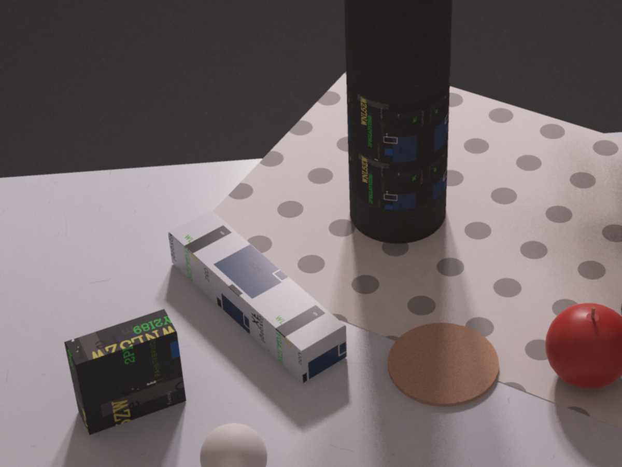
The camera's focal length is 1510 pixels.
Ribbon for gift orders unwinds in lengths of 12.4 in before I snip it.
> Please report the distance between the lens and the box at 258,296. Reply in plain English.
Around 49.3 in.
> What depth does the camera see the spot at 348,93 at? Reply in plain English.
I'd say 50.4 in.
